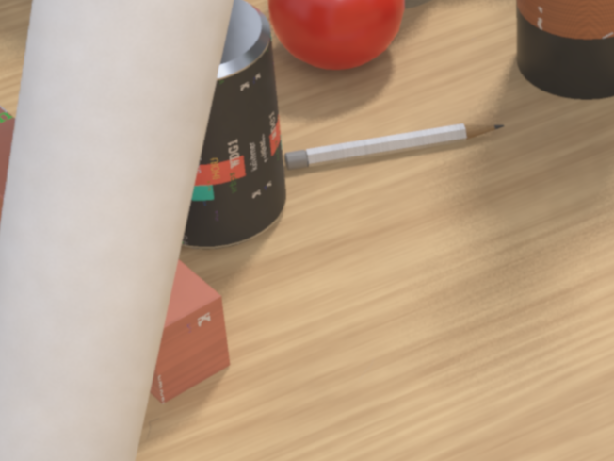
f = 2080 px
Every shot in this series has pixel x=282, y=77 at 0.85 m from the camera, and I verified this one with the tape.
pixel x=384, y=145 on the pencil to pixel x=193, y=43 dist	0.4 m
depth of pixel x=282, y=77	0.85 m
